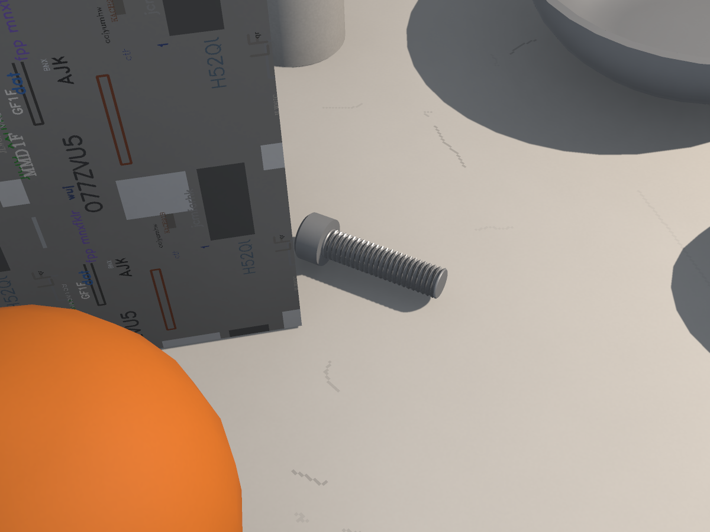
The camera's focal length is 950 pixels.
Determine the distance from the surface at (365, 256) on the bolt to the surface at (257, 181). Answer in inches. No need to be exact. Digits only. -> 2
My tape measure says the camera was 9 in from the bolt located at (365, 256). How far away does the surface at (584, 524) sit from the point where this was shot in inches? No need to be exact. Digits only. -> 7
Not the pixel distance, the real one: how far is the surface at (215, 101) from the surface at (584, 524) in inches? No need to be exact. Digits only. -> 4
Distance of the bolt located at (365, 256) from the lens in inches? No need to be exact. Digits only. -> 9
